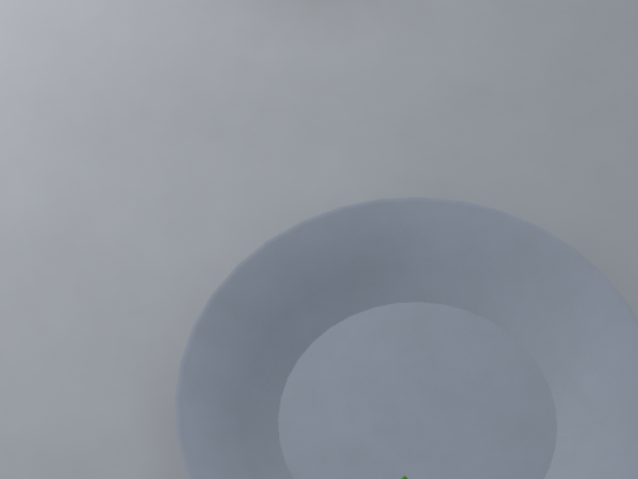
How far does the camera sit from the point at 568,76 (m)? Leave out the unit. 2.13
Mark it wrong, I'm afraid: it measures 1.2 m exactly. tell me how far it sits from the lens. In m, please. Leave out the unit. 1.2
